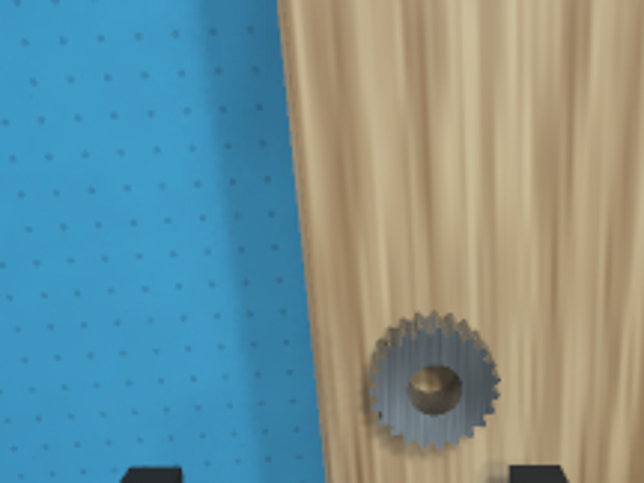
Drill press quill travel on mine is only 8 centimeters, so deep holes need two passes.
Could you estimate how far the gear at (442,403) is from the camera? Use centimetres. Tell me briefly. 15.9 centimetres, roughly.
